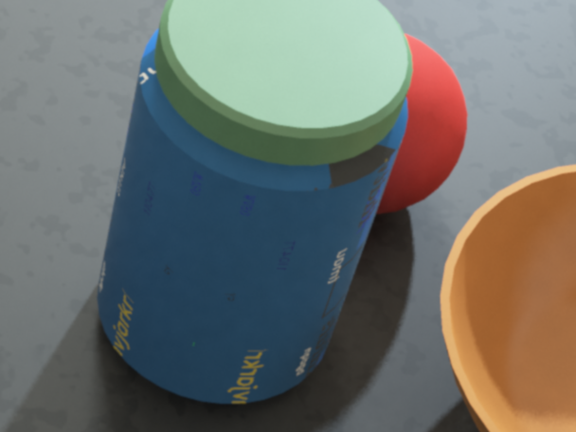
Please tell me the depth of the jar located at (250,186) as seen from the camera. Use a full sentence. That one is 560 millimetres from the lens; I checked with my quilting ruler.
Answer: Along the camera's viewing axis, the jar located at (250,186) is 560 millimetres out.
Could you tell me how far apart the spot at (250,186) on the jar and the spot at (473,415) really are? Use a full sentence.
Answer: The 3D distance between the spot at (250,186) on the jar and the spot at (473,415) comes to 124 millimetres.
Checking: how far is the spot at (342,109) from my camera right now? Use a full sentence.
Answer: The range from the camera to the spot at (342,109) is 557 millimetres.
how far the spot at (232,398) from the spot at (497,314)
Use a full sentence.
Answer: The vector from the spot at (232,398) to the spot at (497,314) has a length of 113 millimetres.
